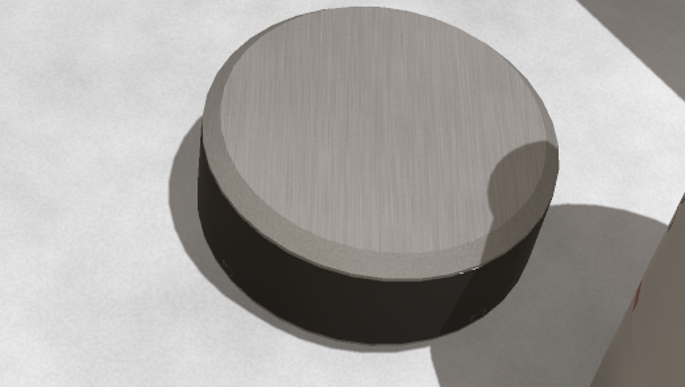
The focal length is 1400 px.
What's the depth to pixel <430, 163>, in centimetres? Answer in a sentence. Its depth is about 32 centimeters.
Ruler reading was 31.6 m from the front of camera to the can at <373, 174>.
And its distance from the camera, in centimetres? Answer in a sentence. I think there's been a mix-up: it looks like 31.6 centimeters, not 31.6 m.
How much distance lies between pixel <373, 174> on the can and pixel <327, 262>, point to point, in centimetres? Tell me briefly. 2.5 centimeters
